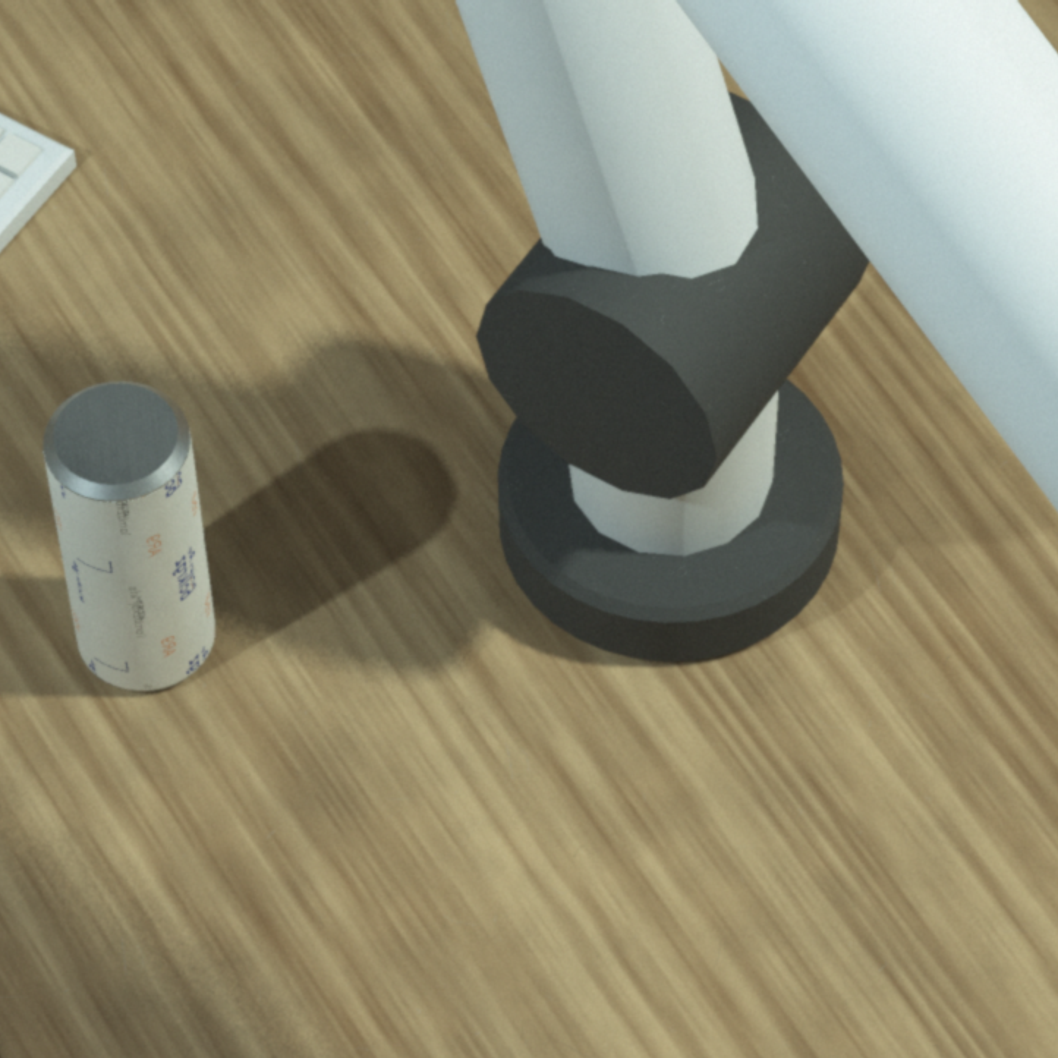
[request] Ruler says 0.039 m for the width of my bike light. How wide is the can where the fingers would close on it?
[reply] 0.05 m.
